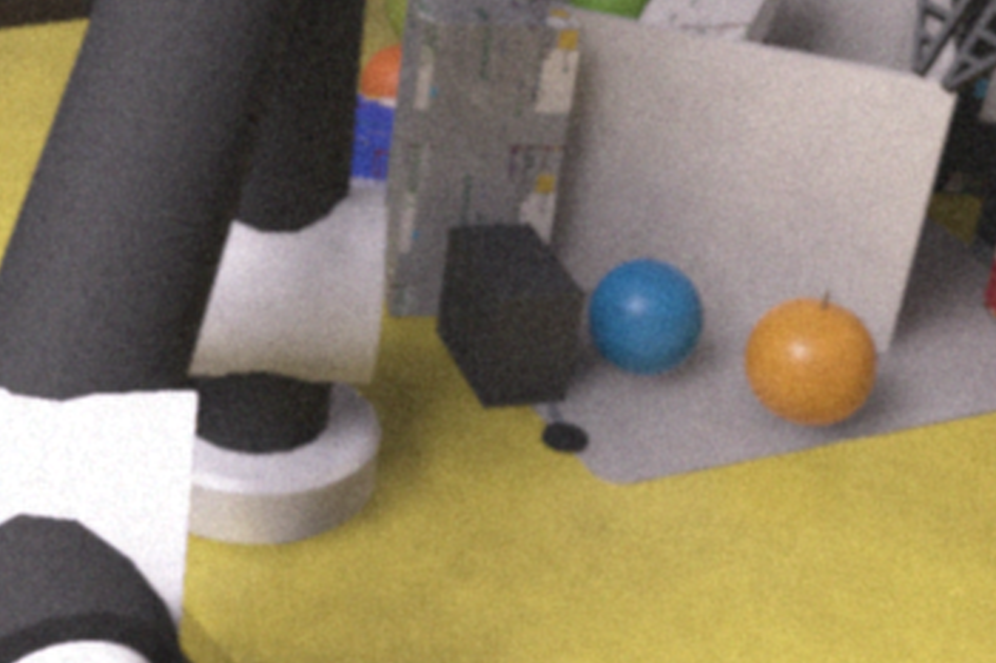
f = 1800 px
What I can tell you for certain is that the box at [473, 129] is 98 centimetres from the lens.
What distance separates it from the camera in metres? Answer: 0.98 m
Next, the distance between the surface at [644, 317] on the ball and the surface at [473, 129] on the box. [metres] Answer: 0.138 m
